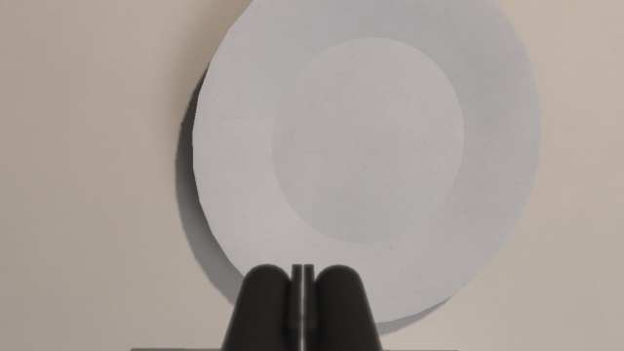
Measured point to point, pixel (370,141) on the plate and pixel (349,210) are 53mm apart.
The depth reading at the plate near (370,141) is 414mm.
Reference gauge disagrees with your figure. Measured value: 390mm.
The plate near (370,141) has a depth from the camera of 390mm.
